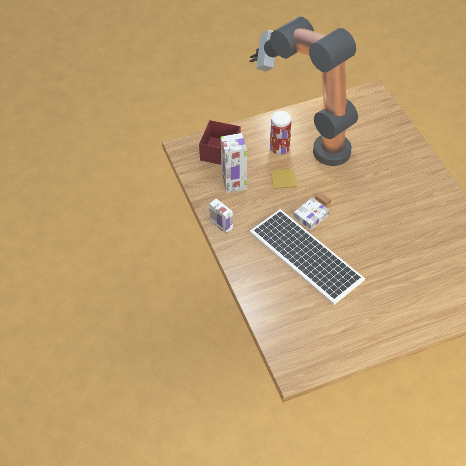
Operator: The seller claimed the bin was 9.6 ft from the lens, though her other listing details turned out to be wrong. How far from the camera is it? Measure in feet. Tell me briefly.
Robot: The distance between the lens and the bin is 9.3 ft.
